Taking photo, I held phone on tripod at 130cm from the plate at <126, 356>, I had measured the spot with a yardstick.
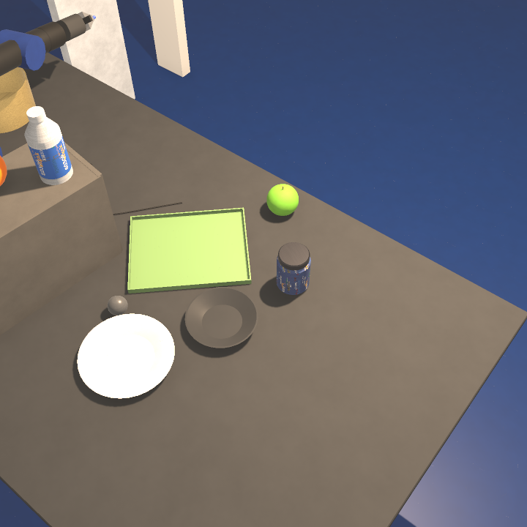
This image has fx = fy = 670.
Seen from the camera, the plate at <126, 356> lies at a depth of 130cm.
